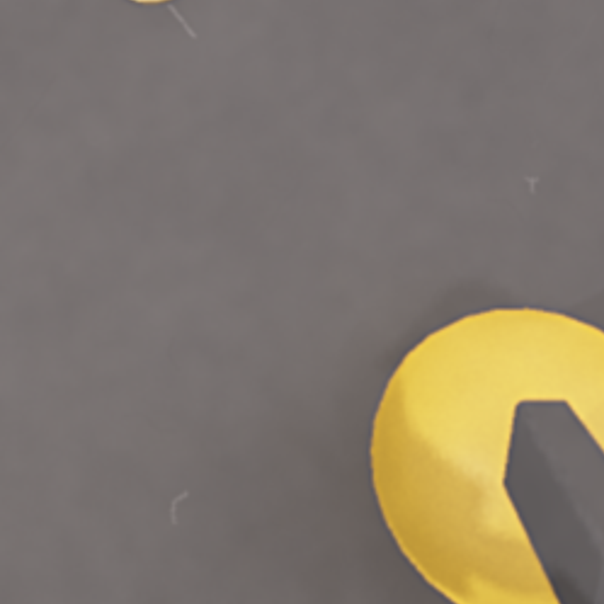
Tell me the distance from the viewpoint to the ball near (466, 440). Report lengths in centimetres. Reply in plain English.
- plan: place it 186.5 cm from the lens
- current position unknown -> The range from the camera to the ball near (466, 440) is 15.1 centimeters.
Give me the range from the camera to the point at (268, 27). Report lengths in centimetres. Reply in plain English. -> In camera coordinates, the point at (268, 27) has a depth of 24.6 centimeters.
